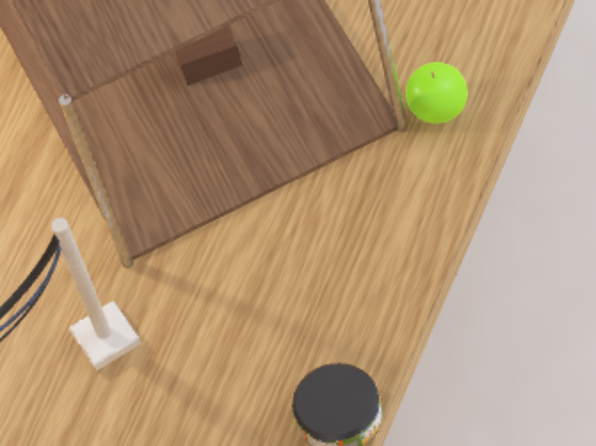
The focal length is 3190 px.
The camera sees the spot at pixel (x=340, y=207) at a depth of 3.26 m.
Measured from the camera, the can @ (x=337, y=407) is 3.1 m away.
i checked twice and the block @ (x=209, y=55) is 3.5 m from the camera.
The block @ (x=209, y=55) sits 3.5 m from the camera.
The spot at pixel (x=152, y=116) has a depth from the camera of 3.52 m.
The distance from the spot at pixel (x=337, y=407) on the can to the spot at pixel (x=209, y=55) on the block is 0.46 m.
